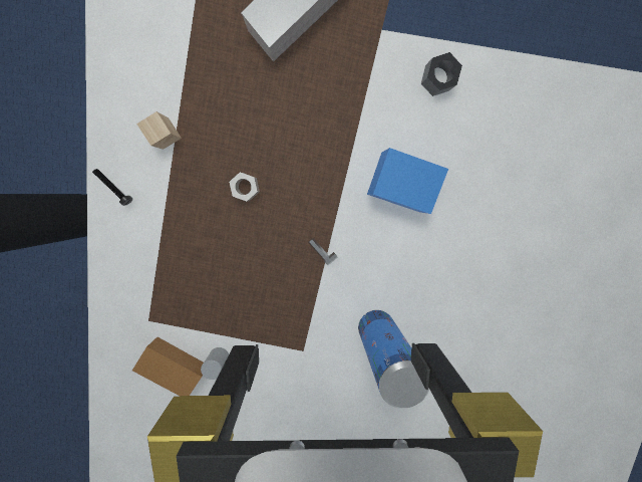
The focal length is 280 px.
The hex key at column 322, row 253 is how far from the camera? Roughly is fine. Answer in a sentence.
The depth of the hex key at column 322, row 253 is 38 cm.
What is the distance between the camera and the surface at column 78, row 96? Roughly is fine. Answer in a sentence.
The depth of the surface at column 78, row 96 is 91 cm.
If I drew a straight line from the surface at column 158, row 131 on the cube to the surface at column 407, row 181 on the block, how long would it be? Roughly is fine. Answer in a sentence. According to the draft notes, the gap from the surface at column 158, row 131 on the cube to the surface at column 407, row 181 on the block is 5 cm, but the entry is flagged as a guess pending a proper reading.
The straight-line distance between the surface at column 158, row 131 on the cube and the surface at column 407, row 181 on the block is 30 cm.
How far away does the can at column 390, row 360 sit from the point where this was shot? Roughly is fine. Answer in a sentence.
The can at column 390, row 360 is at a depth of 29 cm.
